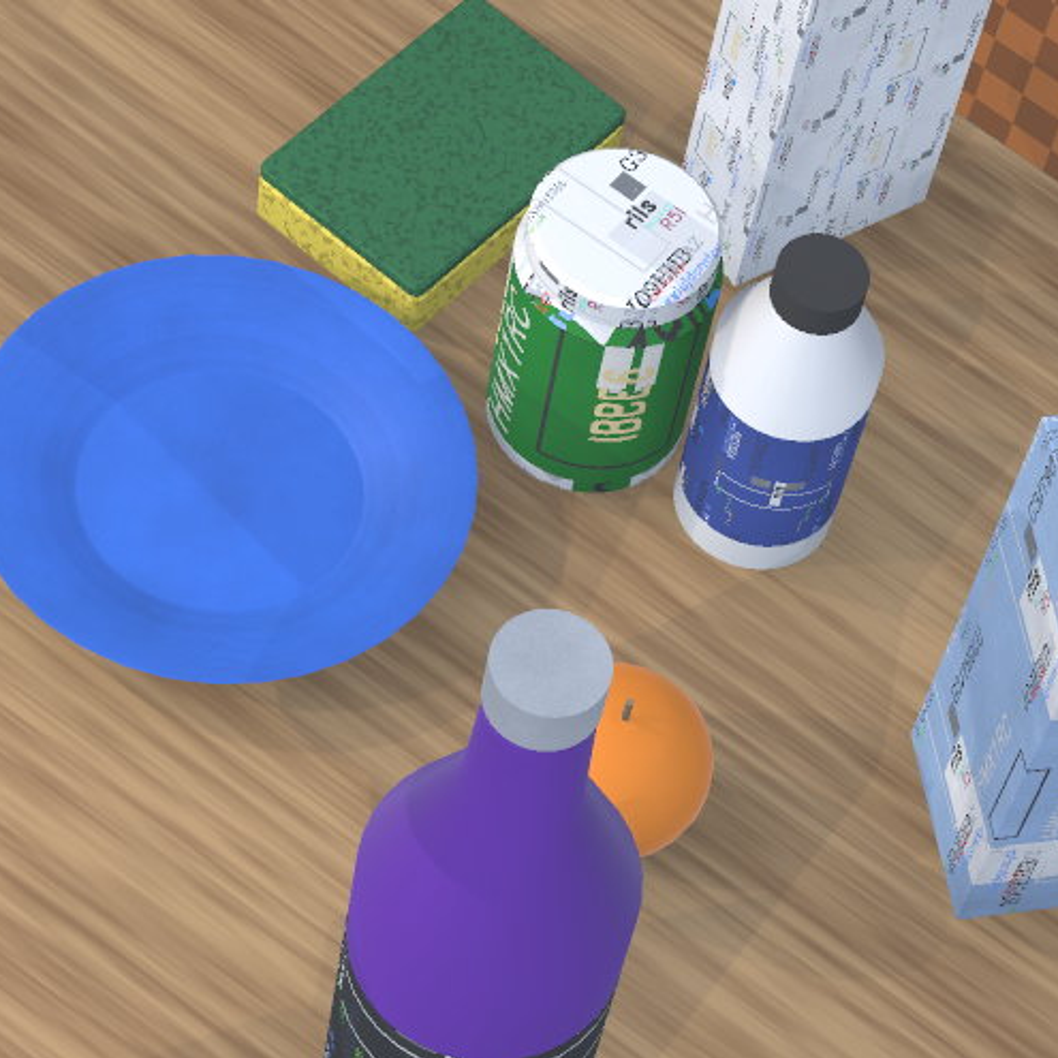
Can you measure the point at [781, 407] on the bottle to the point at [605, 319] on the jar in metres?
0.06 m
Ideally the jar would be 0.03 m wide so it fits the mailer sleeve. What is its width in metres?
0.07 m
